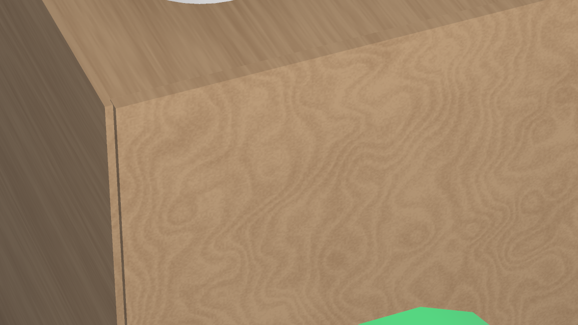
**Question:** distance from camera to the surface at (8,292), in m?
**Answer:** 1.209 m

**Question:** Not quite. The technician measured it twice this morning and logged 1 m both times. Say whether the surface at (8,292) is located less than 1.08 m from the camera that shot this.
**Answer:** yes

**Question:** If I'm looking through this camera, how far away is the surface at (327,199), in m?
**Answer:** 0.815 m

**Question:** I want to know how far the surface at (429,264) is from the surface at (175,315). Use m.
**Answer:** 0.104 m

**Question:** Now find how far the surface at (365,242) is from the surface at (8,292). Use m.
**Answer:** 0.226 m

